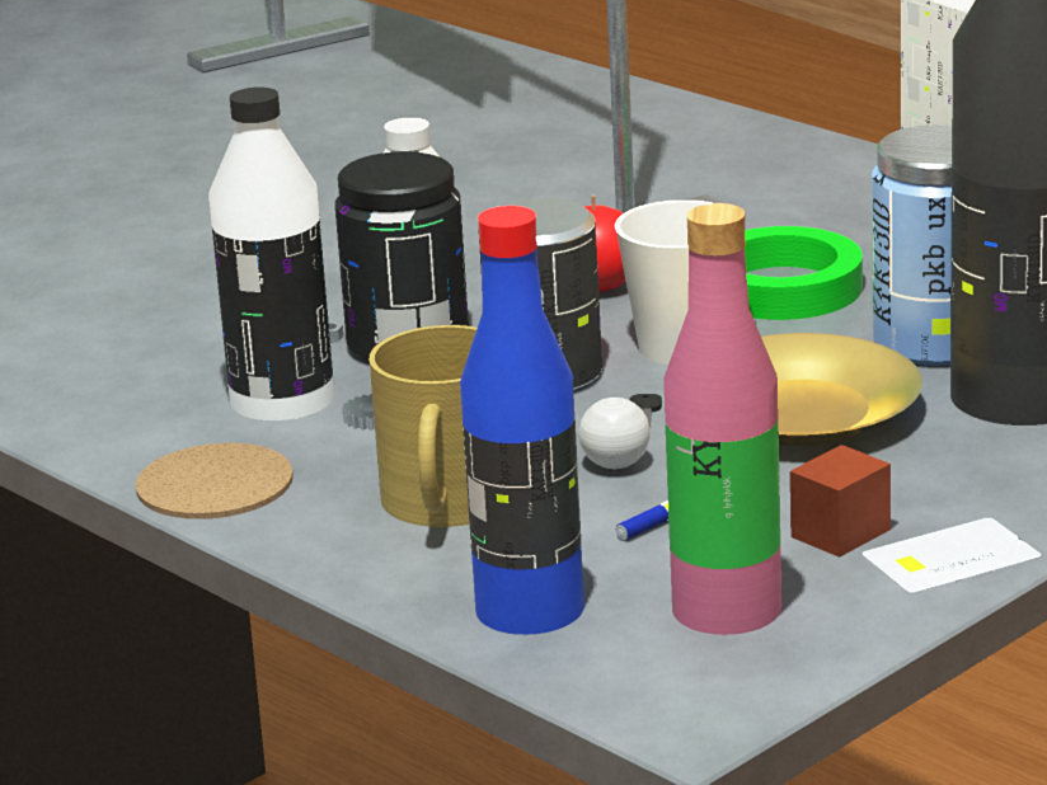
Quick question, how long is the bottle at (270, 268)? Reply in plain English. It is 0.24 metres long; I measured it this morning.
The overall length of the bottle at (270, 268) works out to 0.24 metres.

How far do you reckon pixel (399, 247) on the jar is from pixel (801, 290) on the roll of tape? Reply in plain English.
The direct distance between pixel (399, 247) on the jar and pixel (801, 290) on the roll of tape works out to 0.31 metres.

